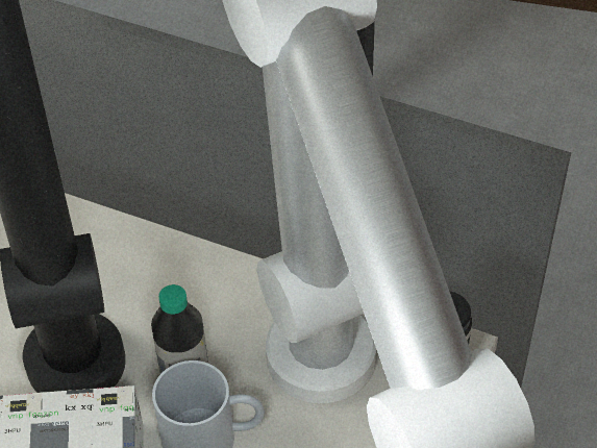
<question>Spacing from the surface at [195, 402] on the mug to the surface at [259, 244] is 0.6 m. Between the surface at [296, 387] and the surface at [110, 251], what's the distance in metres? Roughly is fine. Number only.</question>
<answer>0.4</answer>
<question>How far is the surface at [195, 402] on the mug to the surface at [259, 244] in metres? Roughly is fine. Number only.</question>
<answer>0.6</answer>
